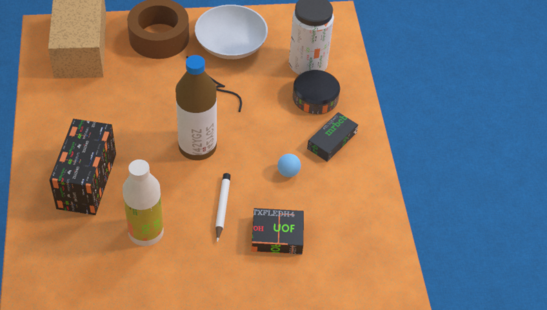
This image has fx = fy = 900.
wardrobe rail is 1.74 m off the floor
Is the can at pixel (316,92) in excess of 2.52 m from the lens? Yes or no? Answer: no
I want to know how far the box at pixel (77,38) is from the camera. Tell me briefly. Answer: Approximately 1.62 m.
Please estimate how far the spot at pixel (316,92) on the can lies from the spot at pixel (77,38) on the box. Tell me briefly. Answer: Just about 0.44 m.
